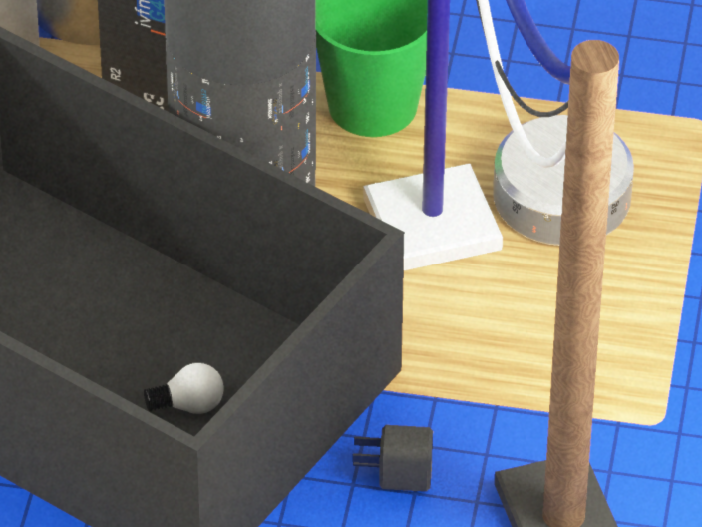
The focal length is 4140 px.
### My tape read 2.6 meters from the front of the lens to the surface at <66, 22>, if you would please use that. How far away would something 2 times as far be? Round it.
5.2 meters

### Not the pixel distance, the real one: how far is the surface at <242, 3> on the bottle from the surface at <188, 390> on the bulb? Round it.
0.2 meters

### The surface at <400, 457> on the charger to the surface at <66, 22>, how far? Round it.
0.4 meters

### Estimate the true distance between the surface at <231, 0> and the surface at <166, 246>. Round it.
0.2 meters

